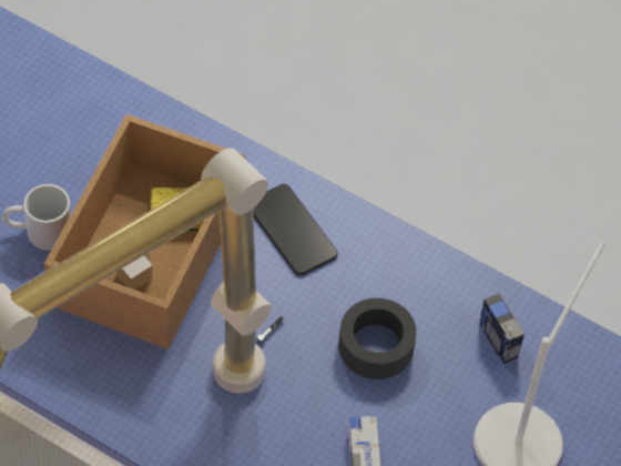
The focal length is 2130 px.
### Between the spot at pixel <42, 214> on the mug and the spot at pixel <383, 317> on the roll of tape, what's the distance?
It's about 0.56 m.

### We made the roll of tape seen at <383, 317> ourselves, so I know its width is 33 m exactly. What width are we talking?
Roughly 0.11 m. The 33 m figure must have the wrong number or unit.

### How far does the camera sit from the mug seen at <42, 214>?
Approximately 3.36 m.

